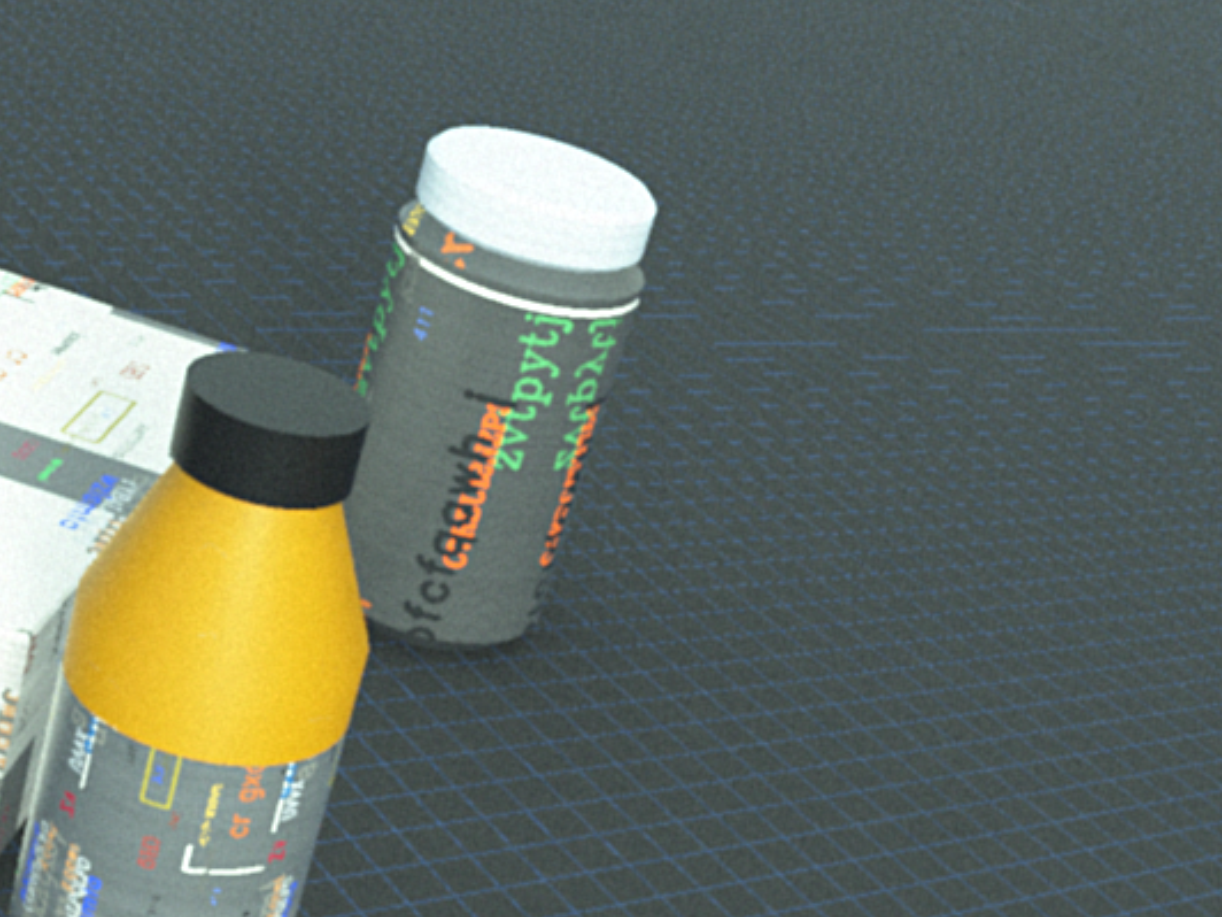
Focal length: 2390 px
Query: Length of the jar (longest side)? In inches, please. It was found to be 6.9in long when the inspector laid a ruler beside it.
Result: 6.9in
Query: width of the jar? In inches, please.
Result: 3.2in
